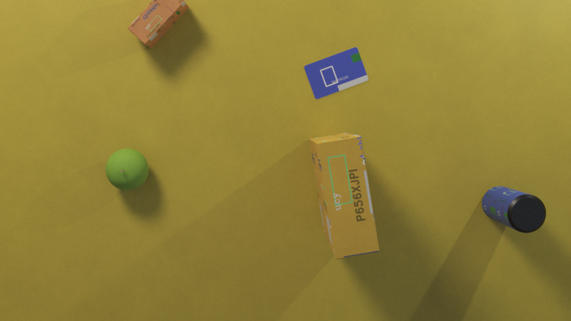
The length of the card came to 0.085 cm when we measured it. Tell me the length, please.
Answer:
About 0.085 m, going by the photo. Is 0.085 cm a typo?
